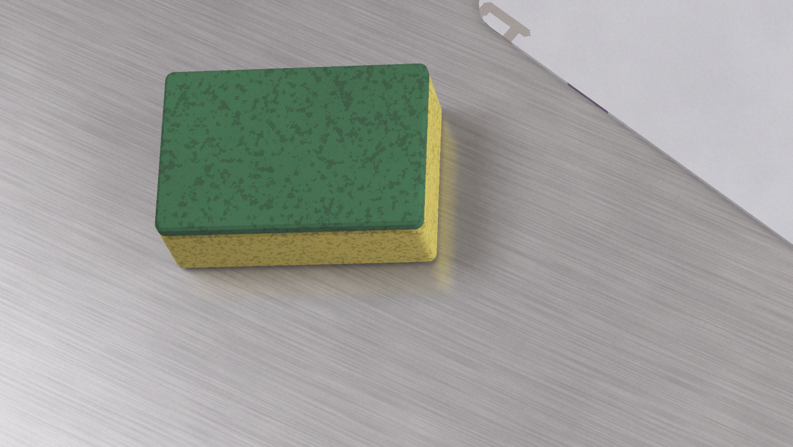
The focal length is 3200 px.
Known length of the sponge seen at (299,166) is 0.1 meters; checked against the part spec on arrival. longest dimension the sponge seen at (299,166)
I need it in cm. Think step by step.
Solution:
True span = 10.0 cm (your figure)
Answer: 10.0 cm
